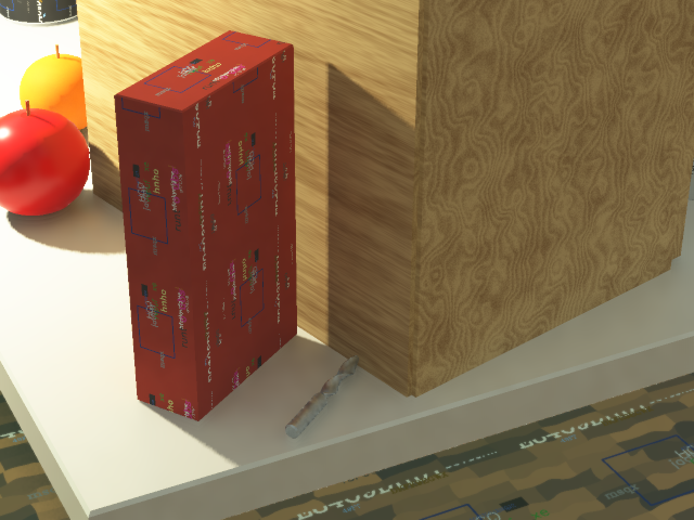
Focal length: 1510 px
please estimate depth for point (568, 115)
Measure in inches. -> ~31.4 inches
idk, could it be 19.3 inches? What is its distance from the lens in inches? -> ~31.4 inches
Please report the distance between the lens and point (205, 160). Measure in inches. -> ~28.5 inches
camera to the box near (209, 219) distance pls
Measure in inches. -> ~29.2 inches
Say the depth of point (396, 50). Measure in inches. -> ~28.3 inches
